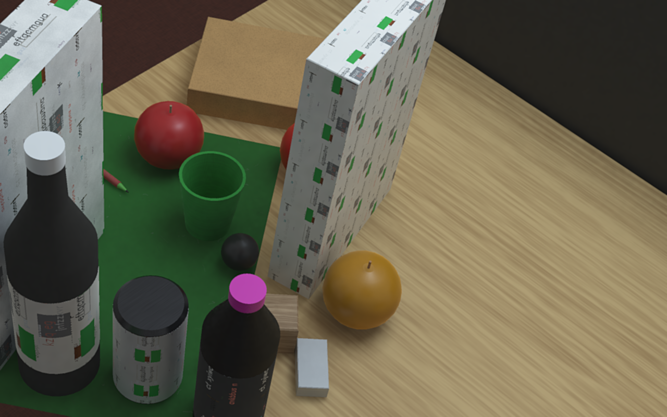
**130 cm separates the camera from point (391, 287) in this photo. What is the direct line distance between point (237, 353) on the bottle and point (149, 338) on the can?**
11 cm.

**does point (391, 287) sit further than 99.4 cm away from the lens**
Yep.

